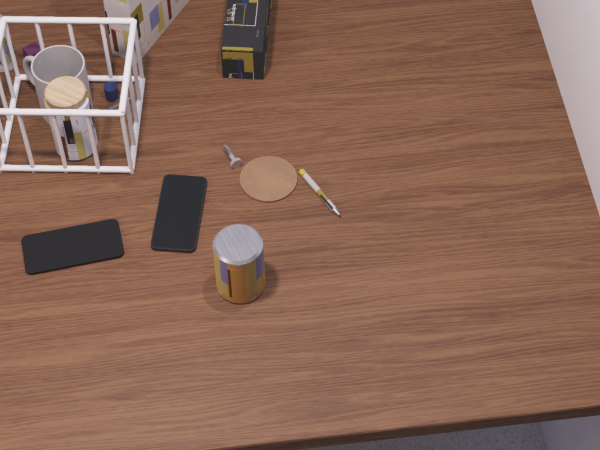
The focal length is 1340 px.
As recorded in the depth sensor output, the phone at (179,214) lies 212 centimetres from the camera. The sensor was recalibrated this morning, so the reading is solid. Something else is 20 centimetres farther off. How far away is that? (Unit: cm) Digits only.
232

